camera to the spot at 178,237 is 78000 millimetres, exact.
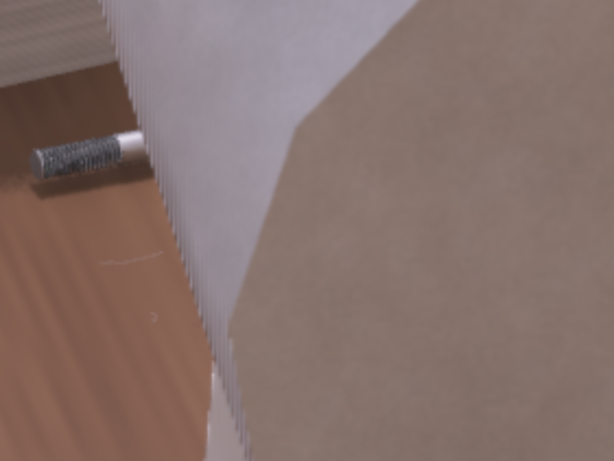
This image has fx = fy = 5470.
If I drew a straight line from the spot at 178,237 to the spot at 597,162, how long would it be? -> 56 millimetres.
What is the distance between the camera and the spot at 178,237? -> That 78000 millimetres doesn't fit this picture. I'd estimate 489 millimetres.
